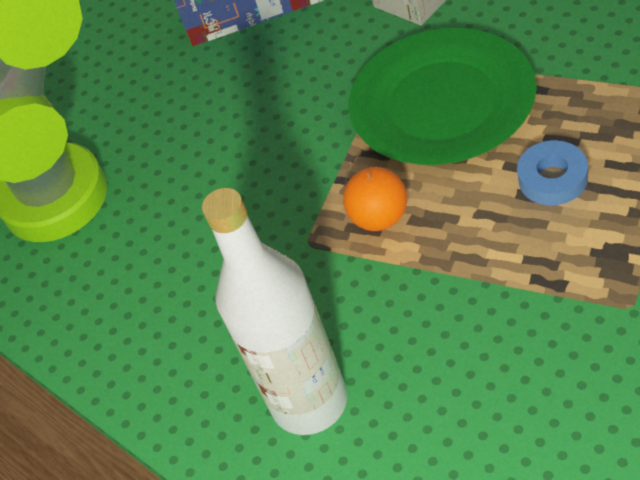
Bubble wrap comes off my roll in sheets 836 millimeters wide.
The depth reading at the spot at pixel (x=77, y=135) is 1339 millimeters.
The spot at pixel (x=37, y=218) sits 1221 millimeters from the camera.
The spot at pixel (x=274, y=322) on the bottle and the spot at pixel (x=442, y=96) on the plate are 462 millimeters apart.
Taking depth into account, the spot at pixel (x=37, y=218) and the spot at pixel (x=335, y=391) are 423 millimeters apart.
